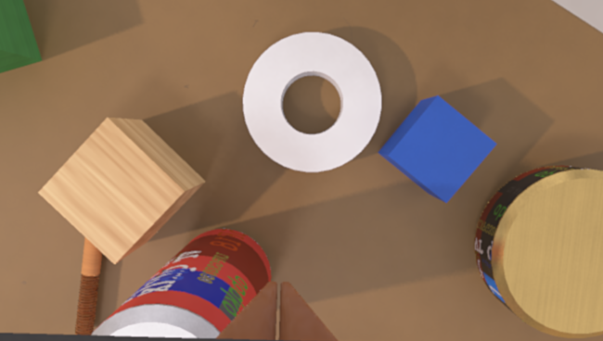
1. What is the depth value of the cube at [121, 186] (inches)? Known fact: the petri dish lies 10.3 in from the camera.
9.3 in, roughly.
